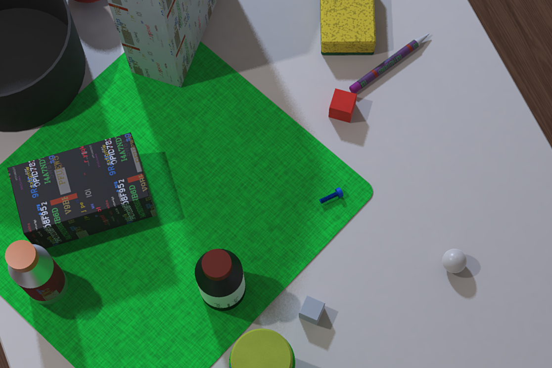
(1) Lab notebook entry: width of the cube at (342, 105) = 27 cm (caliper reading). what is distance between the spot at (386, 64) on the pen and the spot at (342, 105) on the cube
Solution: 84 mm.
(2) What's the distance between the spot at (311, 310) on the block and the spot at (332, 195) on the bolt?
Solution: 139 mm.
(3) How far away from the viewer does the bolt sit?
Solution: 1118 mm.
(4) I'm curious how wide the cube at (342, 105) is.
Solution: About 27 mm, going by the photo. Is 27 cm a typo?
